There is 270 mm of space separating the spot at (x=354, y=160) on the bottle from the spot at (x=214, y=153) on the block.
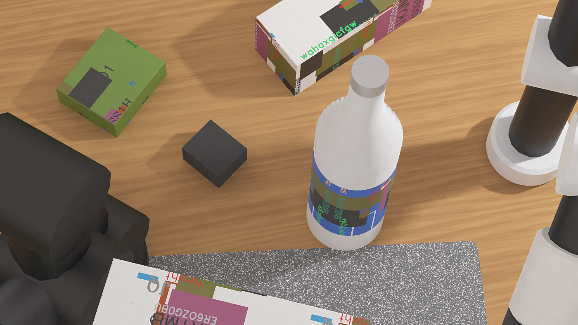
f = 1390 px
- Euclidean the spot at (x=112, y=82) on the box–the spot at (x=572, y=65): 548 mm
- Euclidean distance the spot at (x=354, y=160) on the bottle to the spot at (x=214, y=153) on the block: 270 mm
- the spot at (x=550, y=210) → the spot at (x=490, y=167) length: 87 mm
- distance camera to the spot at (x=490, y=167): 1655 mm
